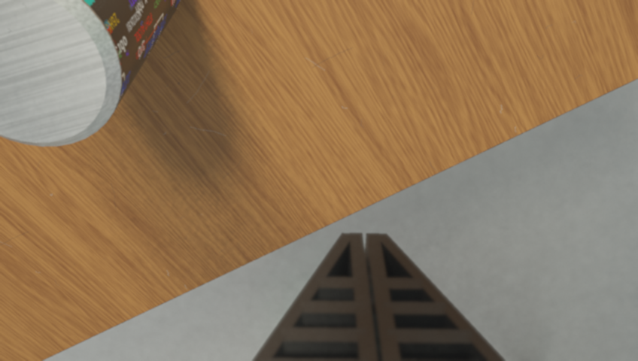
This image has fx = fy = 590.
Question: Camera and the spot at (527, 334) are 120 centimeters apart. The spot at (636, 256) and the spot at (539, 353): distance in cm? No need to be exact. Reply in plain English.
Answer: 30 centimeters

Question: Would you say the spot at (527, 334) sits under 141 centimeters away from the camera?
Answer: Yes.

